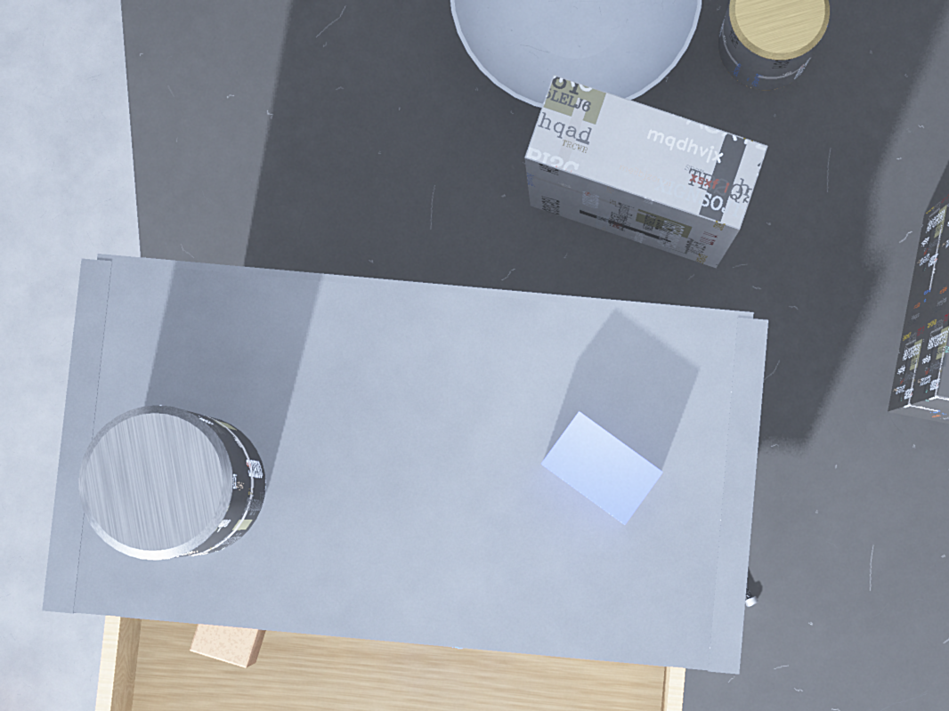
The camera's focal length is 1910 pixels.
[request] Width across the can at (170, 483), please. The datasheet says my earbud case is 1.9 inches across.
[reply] 2.8 inches.
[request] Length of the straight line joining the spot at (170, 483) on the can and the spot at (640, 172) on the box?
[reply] 19.2 inches.
